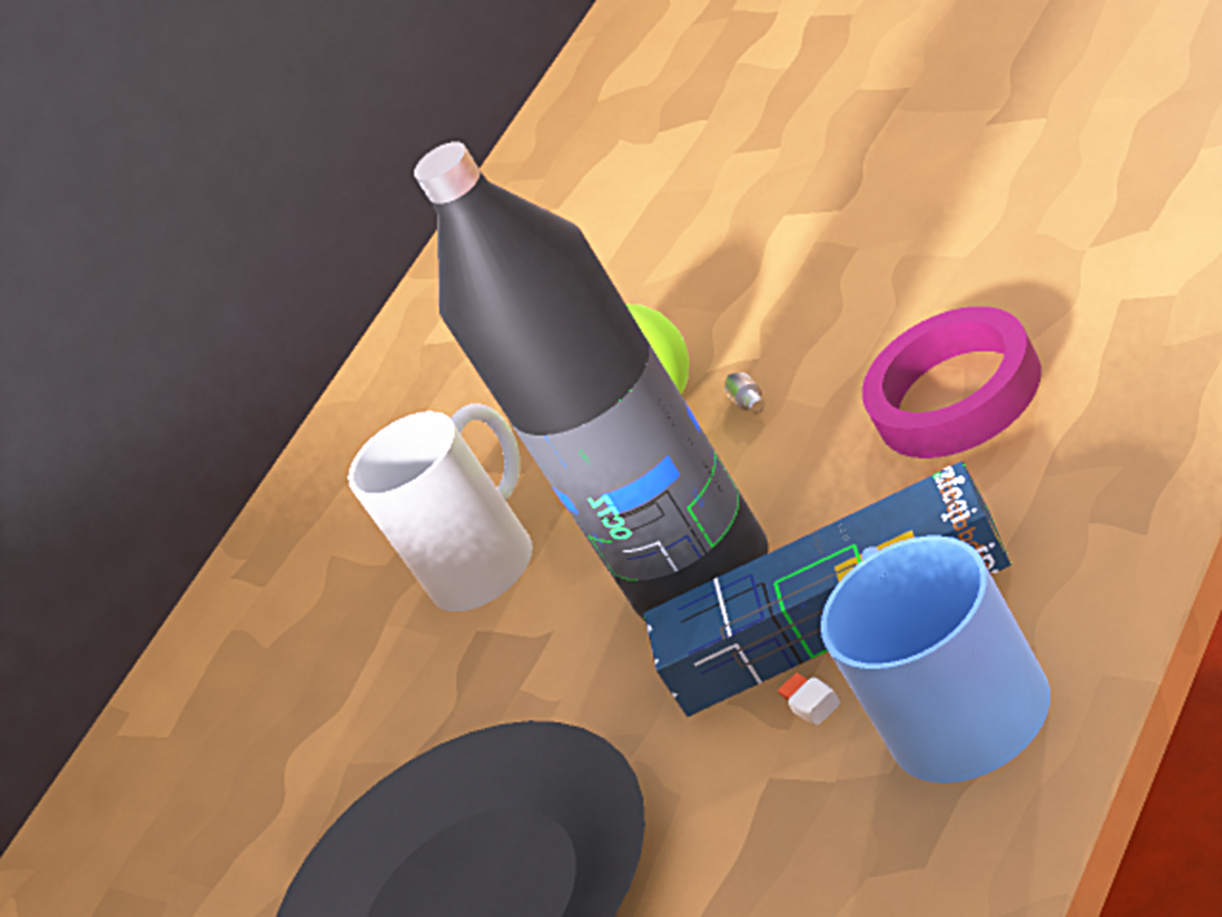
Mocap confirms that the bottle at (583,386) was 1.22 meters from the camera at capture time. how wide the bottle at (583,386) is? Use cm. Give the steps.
Depth ≈ 122.0 cm (from the question)
Edge pixels: (503, 411), (638, 328)
Size in pixels = √((638 - 503)² + (411 - 328)²) = 158 px
Focal length ≈ 2670 px
Real size = depth · size in pixels / focal length = 122.0 · 158 / 2670 = 7.2 cm
